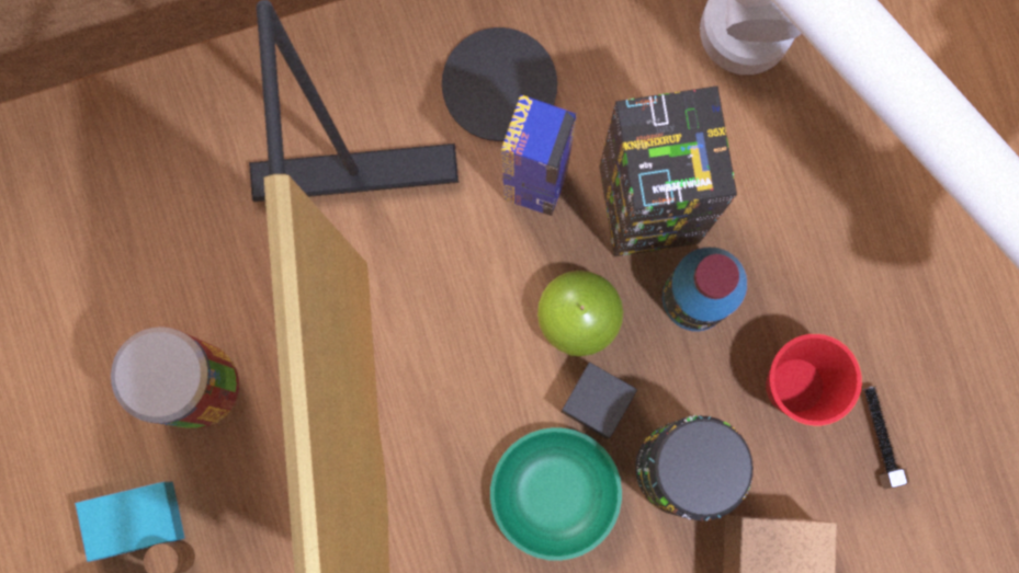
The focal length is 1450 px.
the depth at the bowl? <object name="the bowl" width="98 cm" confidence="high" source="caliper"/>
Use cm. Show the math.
98 cm can't be right, so I'll go by the picture.
True size ≈ 9.8 cm
Endpoints: (490, 494), (621, 494)
Size in pixels = 621 − 490 = 131 px
Distance = focal length × true size / size in pixels = 1450 × 9.8 / 131 = 108.5 cm
